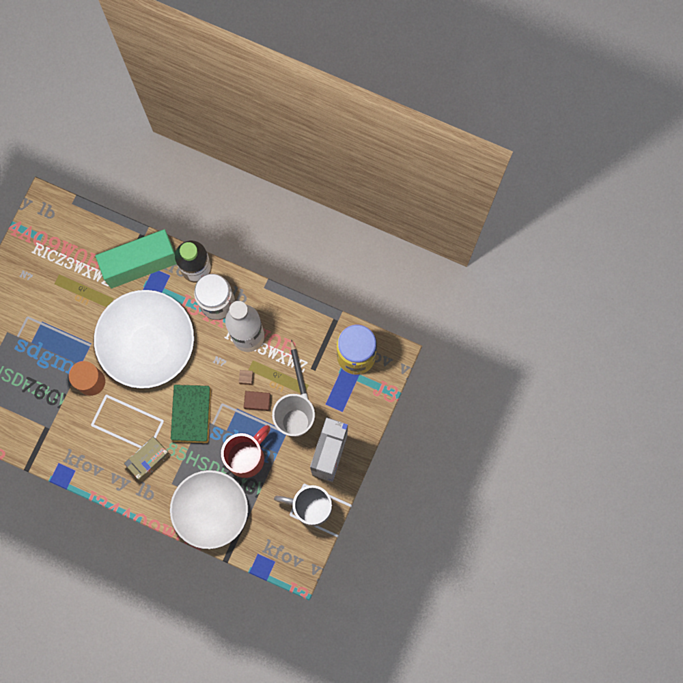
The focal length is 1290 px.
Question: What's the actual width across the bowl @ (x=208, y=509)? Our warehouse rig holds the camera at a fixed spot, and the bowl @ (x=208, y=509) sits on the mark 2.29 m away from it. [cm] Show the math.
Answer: Distance from the camera ~ 229.0 cm (from the question)
Edge pixels: (181, 537), (235, 482)
Apparent size = sqrt((235 - 181)**2 + (537 - 482)**2) = 77 px
True size = distance from the camera * apparent size / focal length = 229.0 * 77 / 1290 = 13.7 cm
